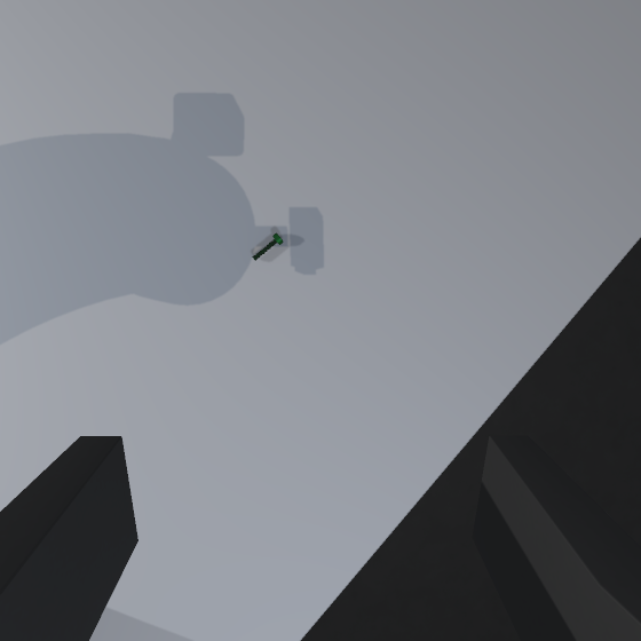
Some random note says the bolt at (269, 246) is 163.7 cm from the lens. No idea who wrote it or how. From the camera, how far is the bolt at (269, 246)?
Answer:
approx. 25.6 cm
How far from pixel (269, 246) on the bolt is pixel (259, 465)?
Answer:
approx. 15 cm
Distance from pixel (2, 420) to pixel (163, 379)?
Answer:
approx. 10.5 cm
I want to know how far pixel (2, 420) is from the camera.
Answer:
approx. 25.8 cm
